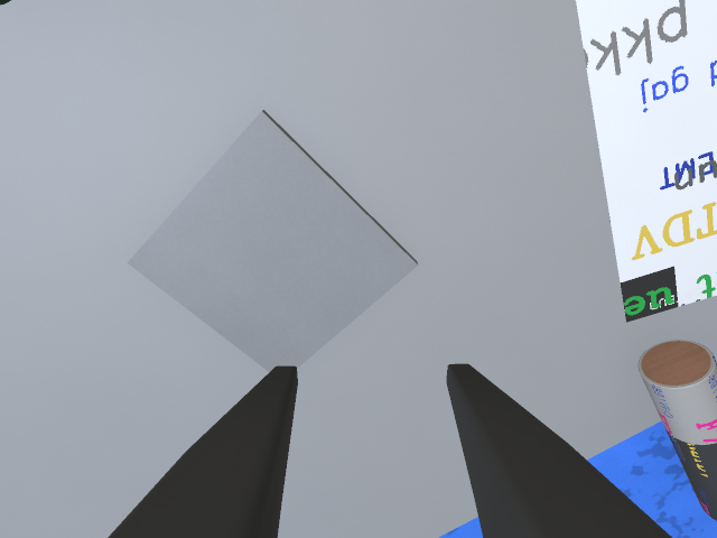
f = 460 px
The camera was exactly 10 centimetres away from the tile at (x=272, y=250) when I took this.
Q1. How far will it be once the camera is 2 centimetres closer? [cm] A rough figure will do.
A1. 8 centimetres

